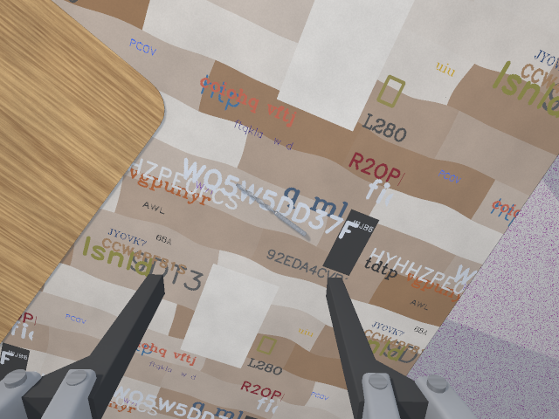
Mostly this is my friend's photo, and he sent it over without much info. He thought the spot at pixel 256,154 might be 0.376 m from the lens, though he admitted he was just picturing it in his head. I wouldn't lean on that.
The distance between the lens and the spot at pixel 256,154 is 0.226 m.
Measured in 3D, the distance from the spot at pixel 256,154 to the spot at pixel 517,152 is 0.166 m.
